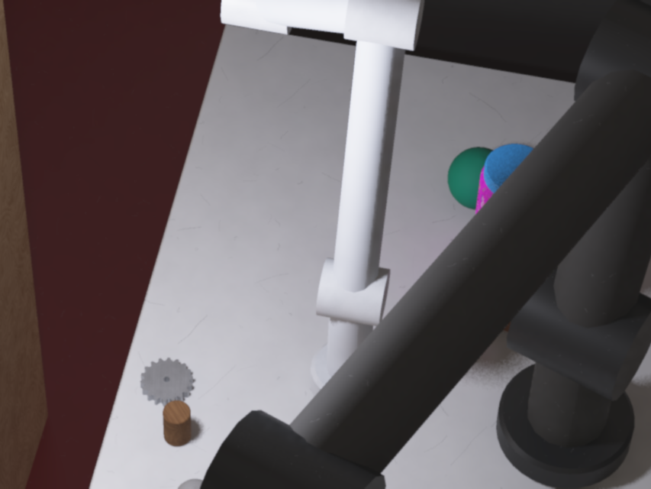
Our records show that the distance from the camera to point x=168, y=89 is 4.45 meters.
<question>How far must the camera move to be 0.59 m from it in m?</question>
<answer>3.86 m</answer>
